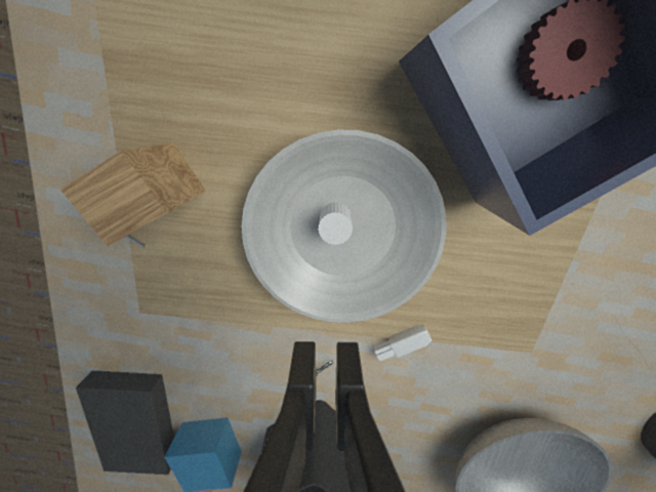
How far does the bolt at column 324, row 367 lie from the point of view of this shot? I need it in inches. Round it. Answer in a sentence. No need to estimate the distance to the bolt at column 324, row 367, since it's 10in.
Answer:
The bolt at column 324, row 367 is at a depth of 10in.
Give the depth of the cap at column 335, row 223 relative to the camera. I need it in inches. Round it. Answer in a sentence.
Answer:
The camera sees the cap at column 335, row 223 at a depth of 7in.
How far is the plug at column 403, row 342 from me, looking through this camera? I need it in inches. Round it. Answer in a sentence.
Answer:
The camera sees the plug at column 403, row 342 at a depth of 9in.
